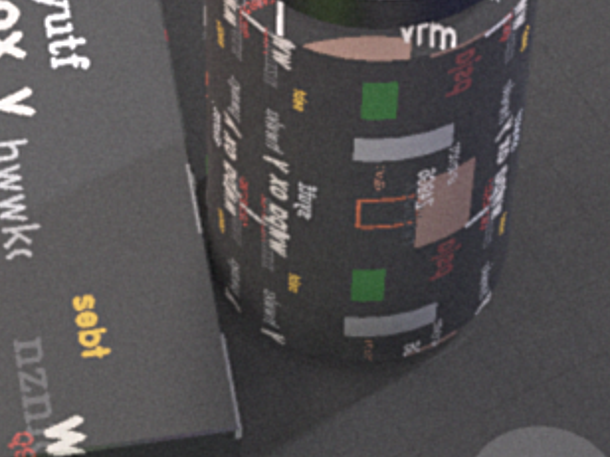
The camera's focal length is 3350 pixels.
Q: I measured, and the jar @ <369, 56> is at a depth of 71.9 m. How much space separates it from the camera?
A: About 71.9 cm, going by the photo. Is 71.9 m a typo?
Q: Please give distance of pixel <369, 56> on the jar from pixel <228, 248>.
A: 10.9 cm.
